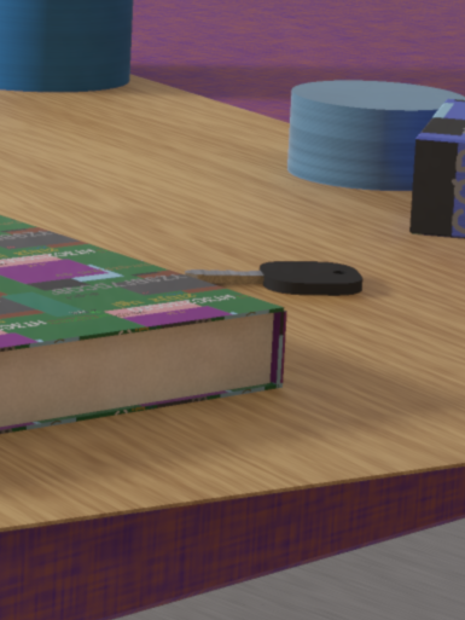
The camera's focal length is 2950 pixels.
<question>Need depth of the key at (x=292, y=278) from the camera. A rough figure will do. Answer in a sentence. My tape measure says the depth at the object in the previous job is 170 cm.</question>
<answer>The depth is 81 cm.</answer>
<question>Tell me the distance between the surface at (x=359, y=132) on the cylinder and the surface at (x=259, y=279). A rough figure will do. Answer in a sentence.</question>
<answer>They're about 15 cm apart.</answer>
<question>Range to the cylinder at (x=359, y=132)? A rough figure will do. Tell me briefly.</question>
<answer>96 cm, roughly.</answer>
